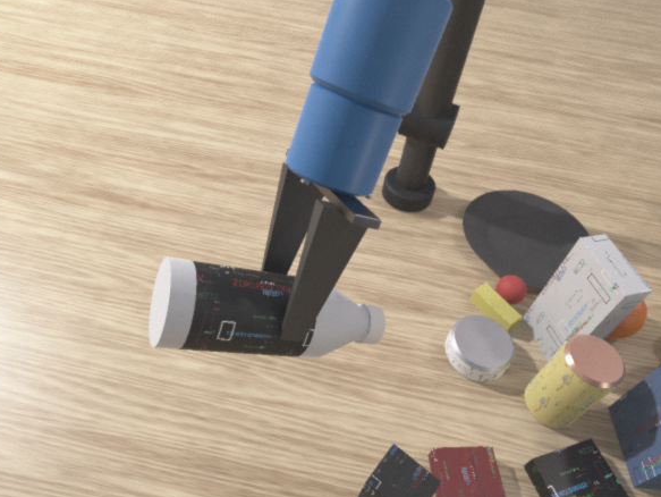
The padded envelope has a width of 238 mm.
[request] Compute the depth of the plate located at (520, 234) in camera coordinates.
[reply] 833 mm.
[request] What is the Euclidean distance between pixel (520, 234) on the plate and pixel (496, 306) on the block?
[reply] 188 mm.
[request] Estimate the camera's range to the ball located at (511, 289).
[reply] 710 mm.
